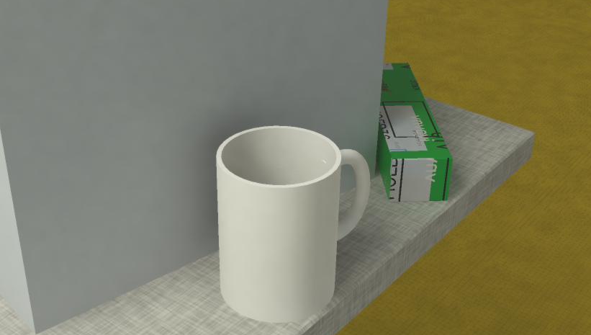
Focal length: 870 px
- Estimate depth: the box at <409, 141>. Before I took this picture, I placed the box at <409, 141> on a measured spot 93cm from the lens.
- 93cm
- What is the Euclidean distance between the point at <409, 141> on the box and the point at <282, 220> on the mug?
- around 27.5cm
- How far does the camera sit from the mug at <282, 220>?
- around 70cm
